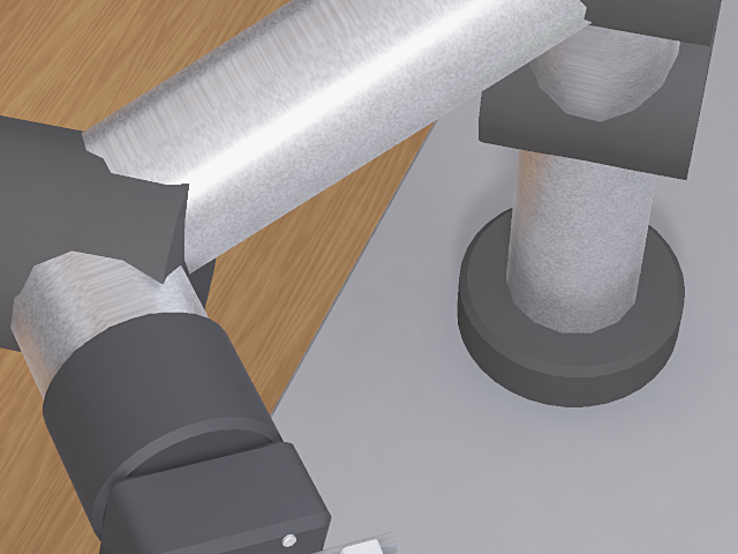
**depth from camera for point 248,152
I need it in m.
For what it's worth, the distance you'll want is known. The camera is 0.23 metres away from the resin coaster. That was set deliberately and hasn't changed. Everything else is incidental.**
0.85

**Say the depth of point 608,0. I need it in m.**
0.845

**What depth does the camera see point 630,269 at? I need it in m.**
1.144

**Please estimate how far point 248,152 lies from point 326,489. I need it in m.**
0.341

